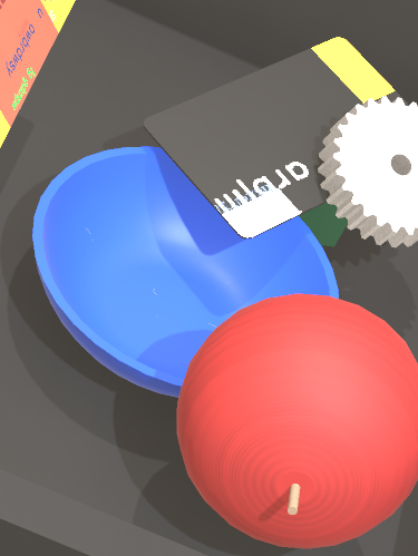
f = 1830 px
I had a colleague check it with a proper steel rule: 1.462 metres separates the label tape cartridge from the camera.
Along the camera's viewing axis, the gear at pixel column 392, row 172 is 0.568 metres out.
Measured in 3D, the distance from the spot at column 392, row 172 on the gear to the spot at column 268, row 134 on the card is 0.042 metres.
